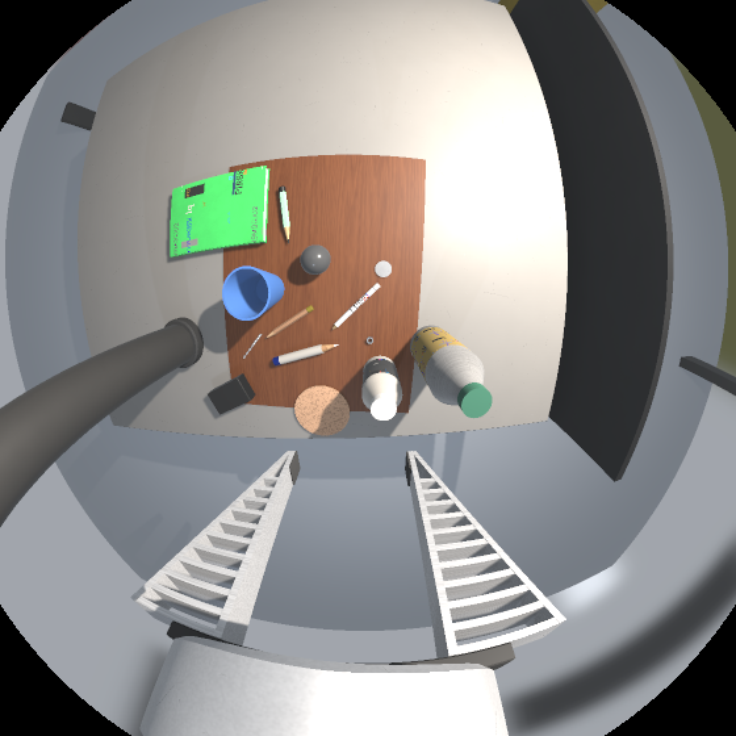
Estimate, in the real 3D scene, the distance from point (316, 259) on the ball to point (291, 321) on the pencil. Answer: about 10.7 cm
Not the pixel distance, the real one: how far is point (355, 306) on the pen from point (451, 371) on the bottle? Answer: about 19 cm
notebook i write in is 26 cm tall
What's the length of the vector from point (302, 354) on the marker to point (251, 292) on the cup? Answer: about 12.4 cm
